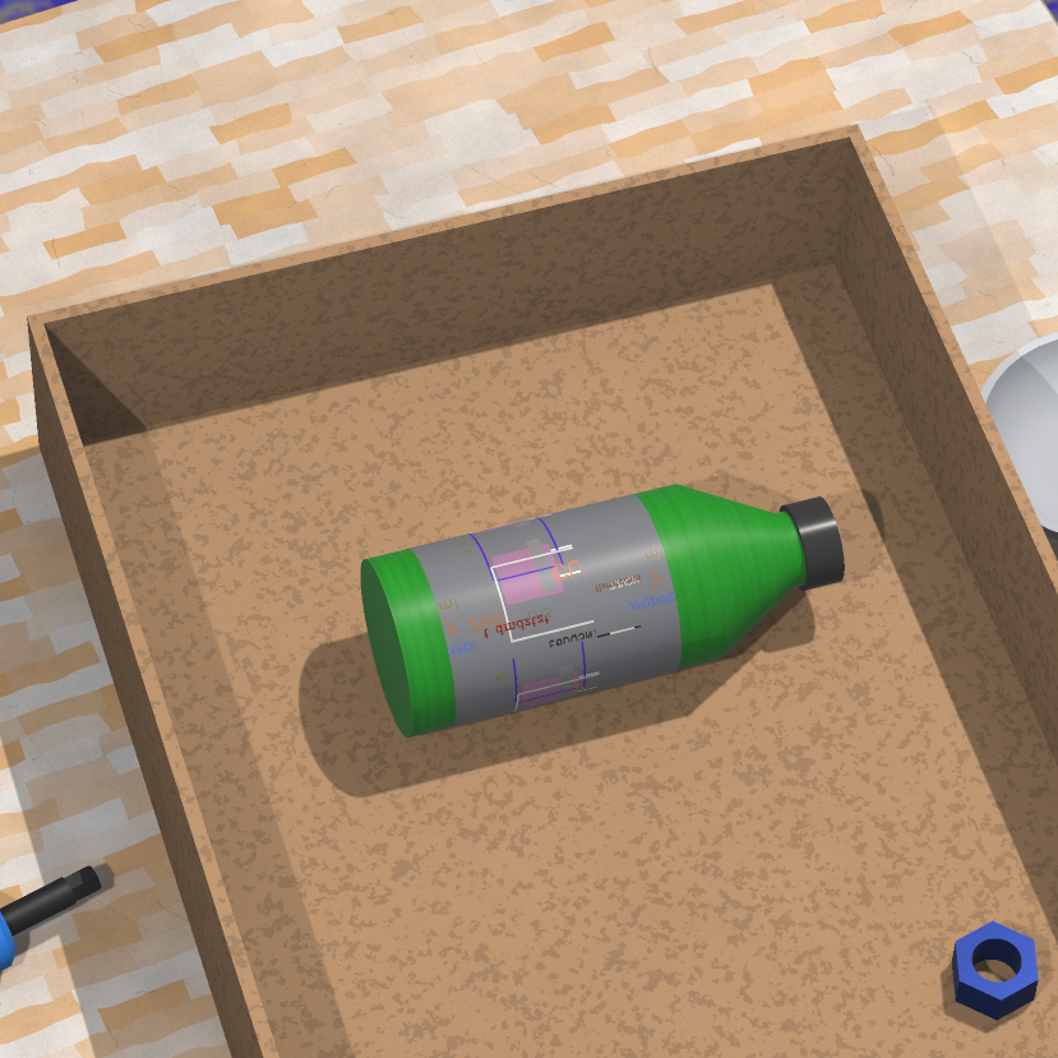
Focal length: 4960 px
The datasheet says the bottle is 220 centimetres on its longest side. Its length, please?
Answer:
220 centimetres can't be right. It looks like about 16 centimetres.
